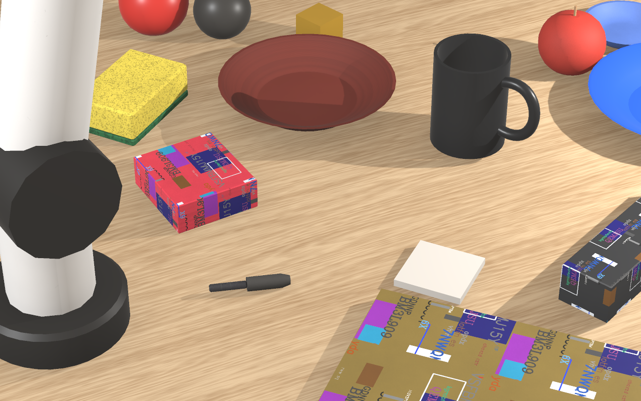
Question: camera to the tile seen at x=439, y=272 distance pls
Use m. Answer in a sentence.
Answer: The distance between the lens and the tile seen at x=439, y=272 is 1.33 m.

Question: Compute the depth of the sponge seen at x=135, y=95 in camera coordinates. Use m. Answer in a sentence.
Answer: The z-distance from the camera to the sponge seen at x=135, y=95 is 1.48 m.

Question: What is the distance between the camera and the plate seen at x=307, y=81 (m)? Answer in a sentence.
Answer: The z-distance from the camera to the plate seen at x=307, y=81 is 1.56 m.

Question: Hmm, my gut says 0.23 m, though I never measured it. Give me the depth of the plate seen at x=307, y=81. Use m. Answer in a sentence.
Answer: Relative to the camera, the plate seen at x=307, y=81 sits at a depth of 1.56 m.

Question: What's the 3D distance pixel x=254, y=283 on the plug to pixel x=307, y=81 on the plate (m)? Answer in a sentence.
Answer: The direct distance between pixel x=254, y=283 on the plug and pixel x=307, y=81 on the plate works out to 0.31 m.

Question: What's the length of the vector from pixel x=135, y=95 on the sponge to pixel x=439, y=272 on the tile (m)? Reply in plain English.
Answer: Straight-line distance, pixel x=135, y=95 on the sponge to pixel x=439, y=272 on the tile: 0.34 m.

